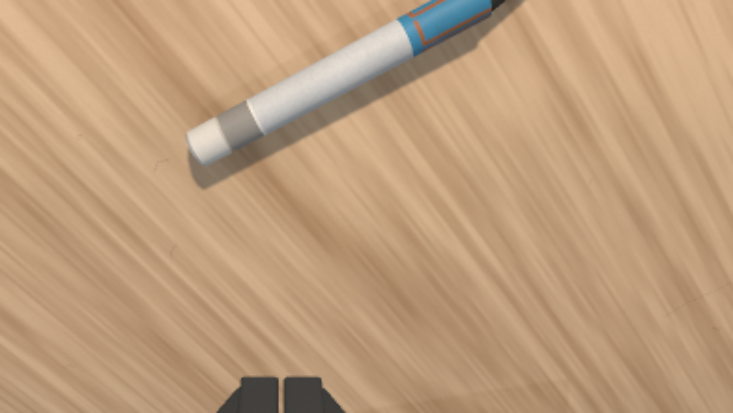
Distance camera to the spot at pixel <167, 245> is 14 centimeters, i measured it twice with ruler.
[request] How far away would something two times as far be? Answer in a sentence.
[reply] Going by the figure you gave, it's 28 centimeters.
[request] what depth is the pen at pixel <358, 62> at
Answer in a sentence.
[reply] The camera is 12.5 centimeters from the pen at pixel <358, 62>.
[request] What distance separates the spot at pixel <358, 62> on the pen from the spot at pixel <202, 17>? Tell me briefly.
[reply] 3.7 centimeters
